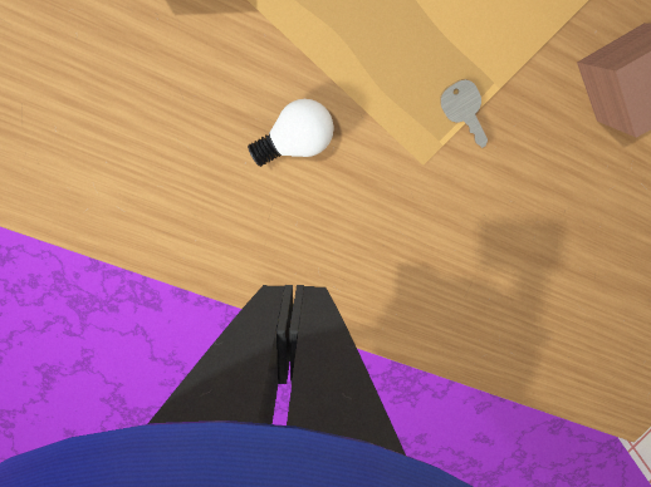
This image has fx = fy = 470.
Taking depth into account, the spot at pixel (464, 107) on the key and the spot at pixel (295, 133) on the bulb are 11 cm apart.
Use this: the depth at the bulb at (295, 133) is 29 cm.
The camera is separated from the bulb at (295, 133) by 29 cm.
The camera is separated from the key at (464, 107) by 31 cm.
